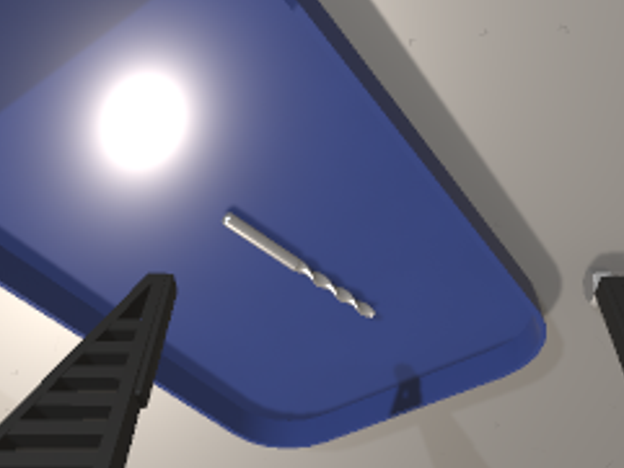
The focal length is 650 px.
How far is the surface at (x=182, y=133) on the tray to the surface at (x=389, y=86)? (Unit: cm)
6.4cm
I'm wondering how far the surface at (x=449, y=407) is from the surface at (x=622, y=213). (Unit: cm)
13.2cm
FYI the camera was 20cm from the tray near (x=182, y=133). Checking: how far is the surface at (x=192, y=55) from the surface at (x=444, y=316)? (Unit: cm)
14.3cm
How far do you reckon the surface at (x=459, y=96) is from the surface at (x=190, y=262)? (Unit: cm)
11.4cm
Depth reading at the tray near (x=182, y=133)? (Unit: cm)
20cm
